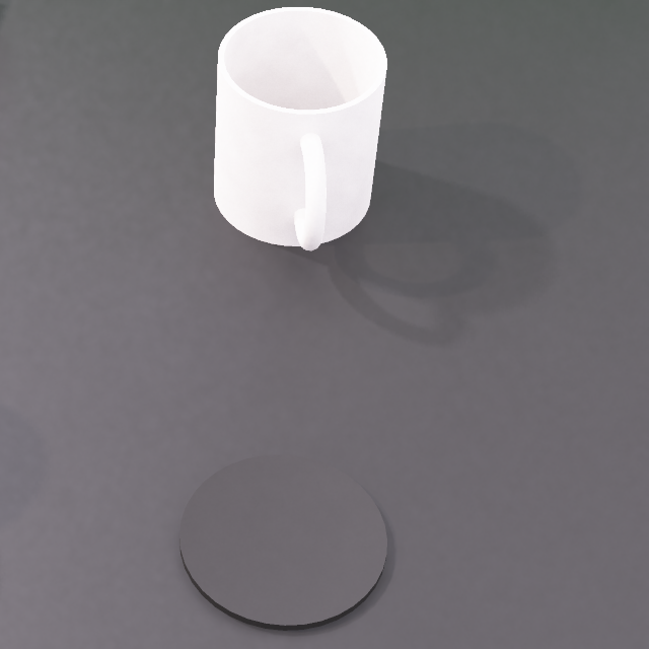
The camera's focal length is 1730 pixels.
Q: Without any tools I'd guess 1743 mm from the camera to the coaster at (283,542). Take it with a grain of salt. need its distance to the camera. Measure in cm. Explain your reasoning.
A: Physical size ~ 9.0 cm
Edge pixels: (179, 542), (386, 542)
Size in the image = 386 - 179 = 207 px
Depth = focal length * physical size / size in the image = 1730 * 9.0 / 207 = 75.2 cm
